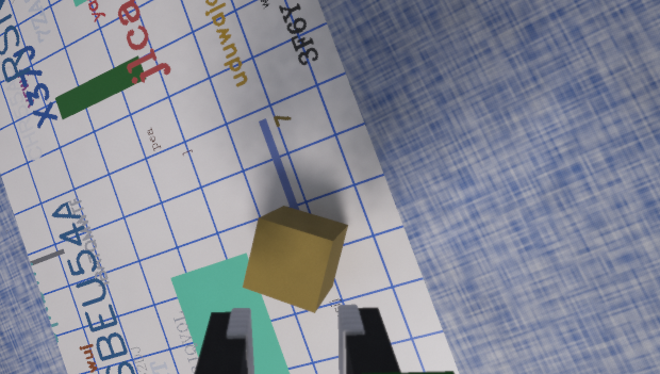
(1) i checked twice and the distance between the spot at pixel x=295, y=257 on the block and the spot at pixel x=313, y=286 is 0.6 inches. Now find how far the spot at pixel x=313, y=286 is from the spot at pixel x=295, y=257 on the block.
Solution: 0.6 inches.
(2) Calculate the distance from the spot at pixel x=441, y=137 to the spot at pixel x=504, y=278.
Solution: 2.9 inches.
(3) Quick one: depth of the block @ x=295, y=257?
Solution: 8.9 inches.
